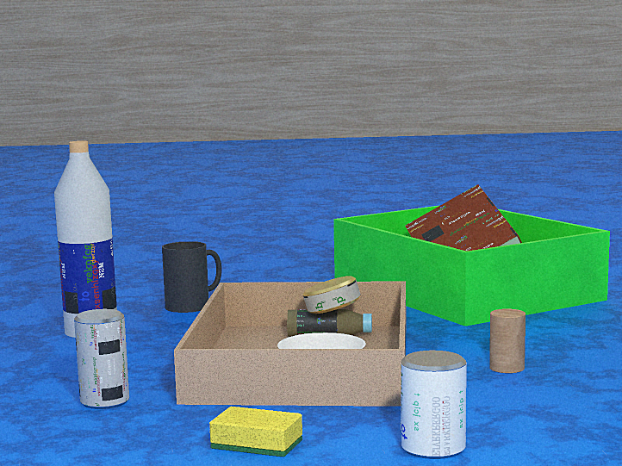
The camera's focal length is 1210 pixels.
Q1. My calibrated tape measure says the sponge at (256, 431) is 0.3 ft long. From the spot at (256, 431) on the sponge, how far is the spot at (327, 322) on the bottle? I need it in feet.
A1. 1.3 ft

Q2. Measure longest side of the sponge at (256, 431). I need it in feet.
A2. 0.3 ft

